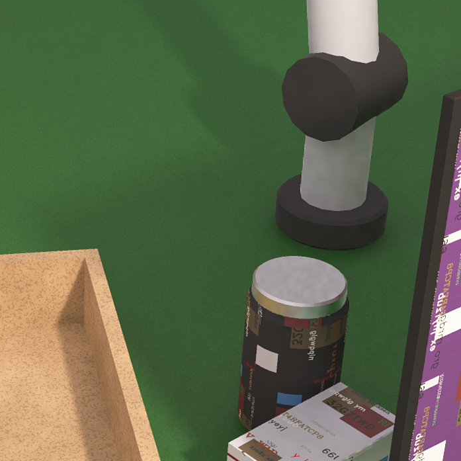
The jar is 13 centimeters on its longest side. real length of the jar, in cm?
13 cm

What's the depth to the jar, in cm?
122.9 cm

